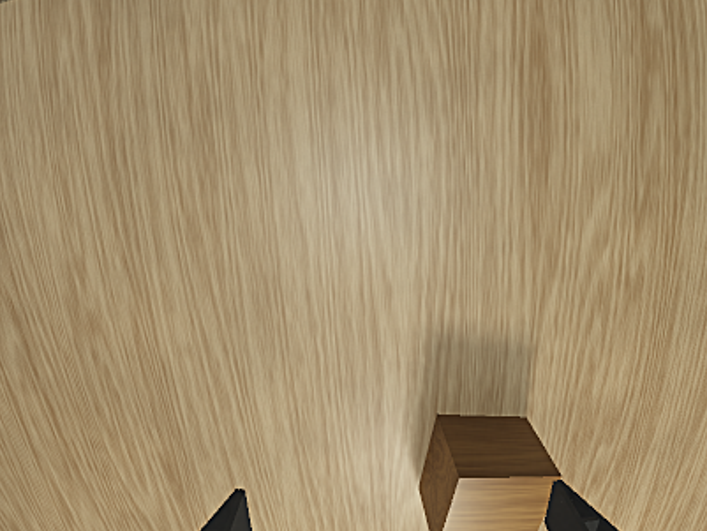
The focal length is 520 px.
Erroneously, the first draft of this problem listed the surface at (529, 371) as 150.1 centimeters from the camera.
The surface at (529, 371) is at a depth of 26.6 centimeters.
